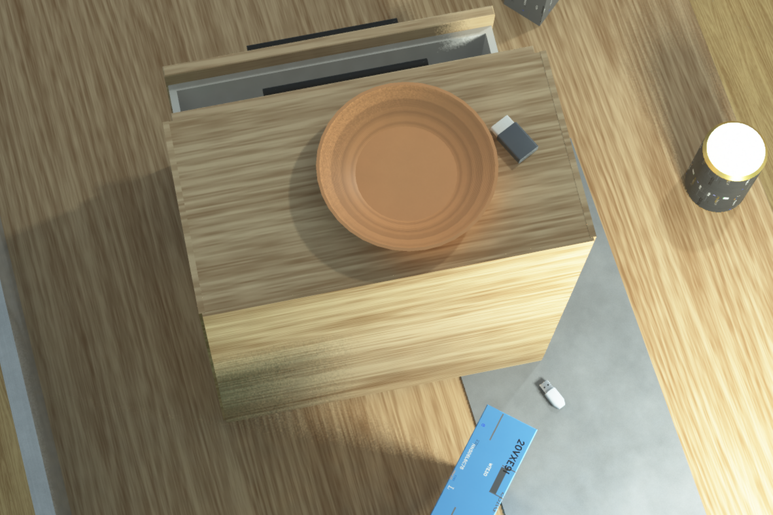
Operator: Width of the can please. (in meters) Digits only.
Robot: 0.07
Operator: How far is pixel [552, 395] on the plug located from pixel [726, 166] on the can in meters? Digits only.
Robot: 0.33
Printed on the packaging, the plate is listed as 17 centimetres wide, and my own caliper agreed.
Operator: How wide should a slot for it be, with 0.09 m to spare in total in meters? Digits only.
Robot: 0.26
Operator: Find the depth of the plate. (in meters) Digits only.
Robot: 1.64
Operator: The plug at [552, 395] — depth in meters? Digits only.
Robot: 1.99
